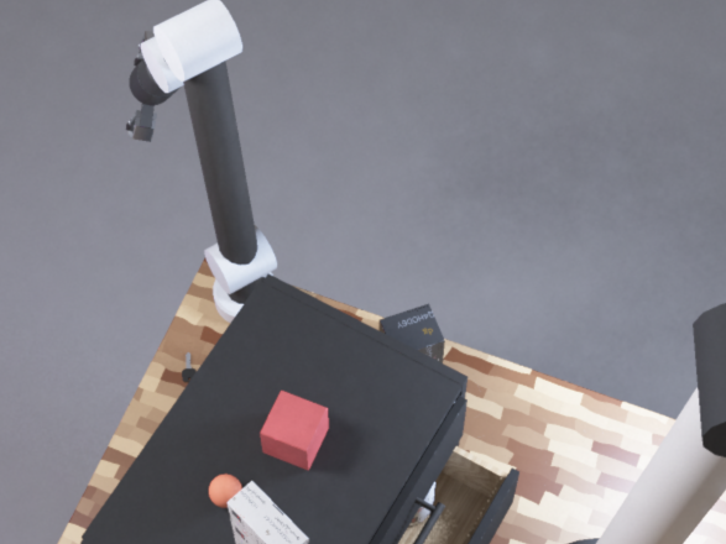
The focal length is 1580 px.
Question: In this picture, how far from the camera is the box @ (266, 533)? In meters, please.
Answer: 1.66m

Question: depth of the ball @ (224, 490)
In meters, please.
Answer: 1.84m

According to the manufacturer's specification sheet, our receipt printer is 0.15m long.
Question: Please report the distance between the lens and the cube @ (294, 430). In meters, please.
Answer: 1.85m

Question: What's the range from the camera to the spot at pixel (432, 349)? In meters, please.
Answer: 2.16m

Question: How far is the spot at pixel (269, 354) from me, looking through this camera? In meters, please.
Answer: 1.96m

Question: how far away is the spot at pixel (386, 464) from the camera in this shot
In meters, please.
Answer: 1.89m

